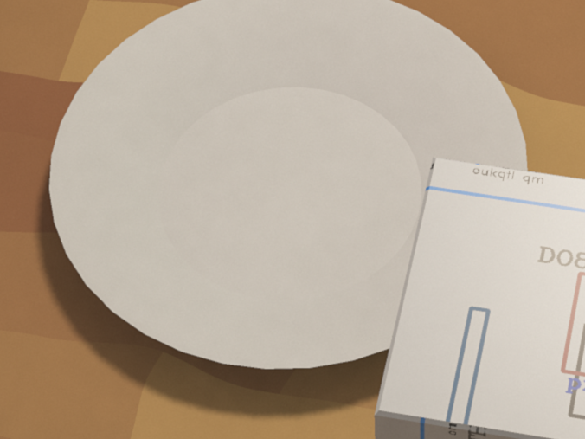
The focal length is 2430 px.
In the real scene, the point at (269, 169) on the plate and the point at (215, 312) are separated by 0.061 m, point to point.
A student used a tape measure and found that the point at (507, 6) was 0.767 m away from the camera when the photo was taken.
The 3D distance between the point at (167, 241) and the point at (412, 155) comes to 0.079 m.
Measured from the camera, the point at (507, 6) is 0.767 m away.
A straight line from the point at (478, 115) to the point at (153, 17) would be 0.114 m long.
